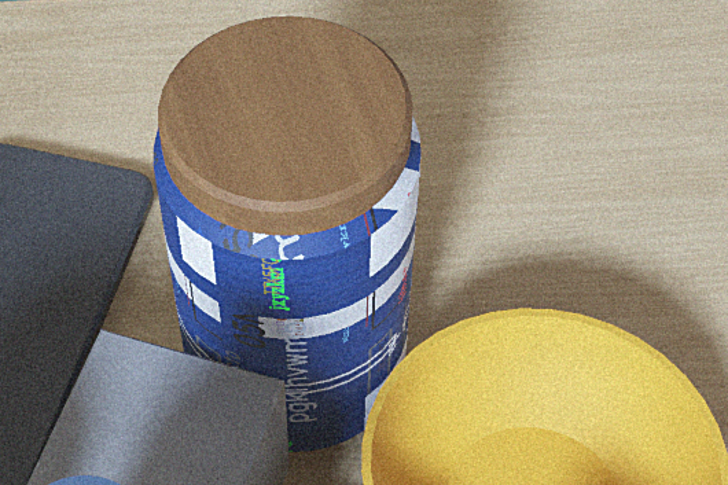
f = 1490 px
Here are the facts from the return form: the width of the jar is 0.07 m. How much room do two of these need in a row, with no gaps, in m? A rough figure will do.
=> 0.14 m
